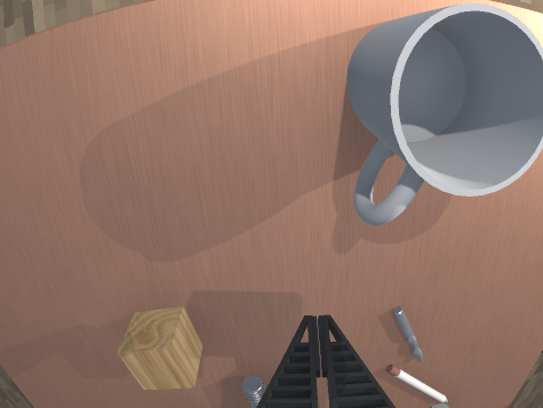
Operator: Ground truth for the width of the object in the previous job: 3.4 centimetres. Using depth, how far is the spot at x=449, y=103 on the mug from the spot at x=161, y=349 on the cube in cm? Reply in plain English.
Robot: The straight-line distance between the spot at x=449, y=103 on the mug and the spot at x=161, y=349 on the cube is 24.5cm.
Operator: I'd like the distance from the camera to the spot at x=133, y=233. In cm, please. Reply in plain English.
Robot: In camera coordinates, the spot at x=133, y=233 has a depth of 23.1cm.
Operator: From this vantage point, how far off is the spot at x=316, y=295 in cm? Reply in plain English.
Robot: The distance between the lens and the spot at x=316, y=295 is 25cm.
